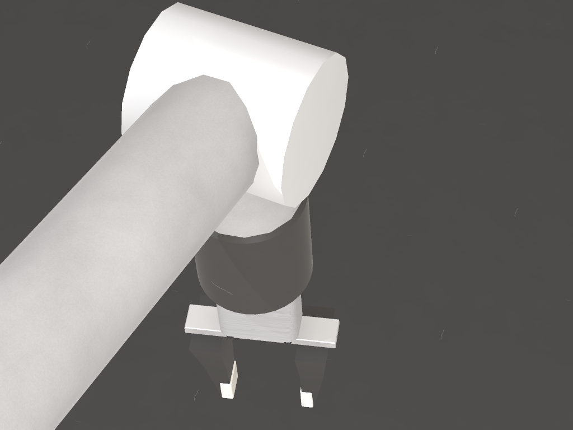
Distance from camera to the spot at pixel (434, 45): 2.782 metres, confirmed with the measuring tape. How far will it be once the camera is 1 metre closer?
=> 1.782 metres
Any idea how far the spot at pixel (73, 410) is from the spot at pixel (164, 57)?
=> 1.586 metres
